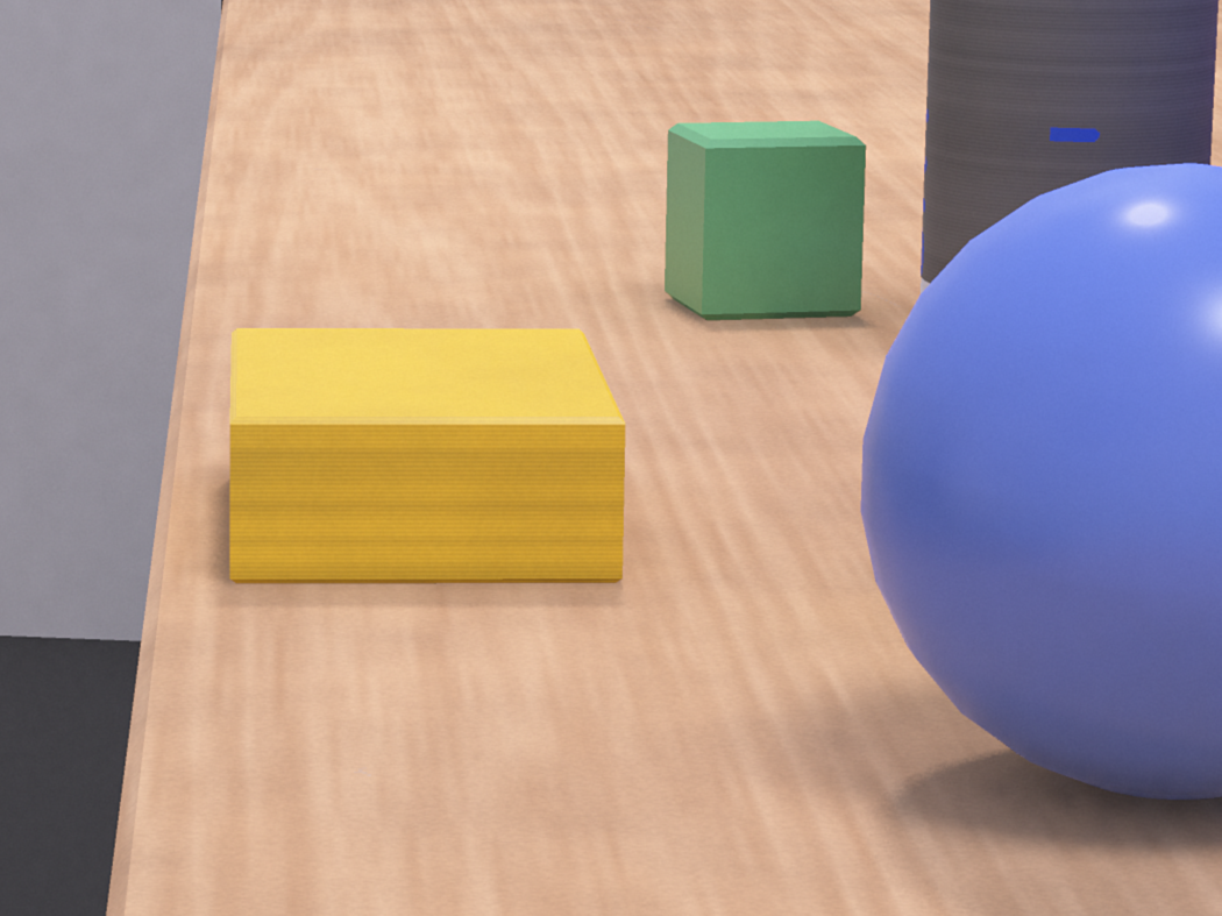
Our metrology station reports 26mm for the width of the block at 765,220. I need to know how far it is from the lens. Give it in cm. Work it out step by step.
Physical span = 2.6 cm, as given
Opposite edges: (666, 221), (862, 221)
Span in the image = 862 − 666 = 196 px
Focal length ≈ 4110 px
Distance from the camera = focal length × physical span / span in the image = 4110 × 2.6 / 196 = 54.5 cm
